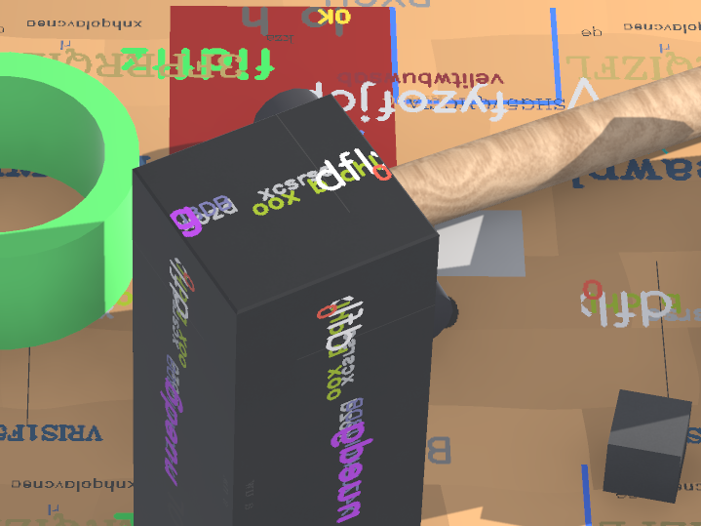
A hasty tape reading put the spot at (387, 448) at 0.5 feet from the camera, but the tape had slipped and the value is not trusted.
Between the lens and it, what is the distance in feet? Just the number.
5

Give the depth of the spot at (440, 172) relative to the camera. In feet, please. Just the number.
5.7

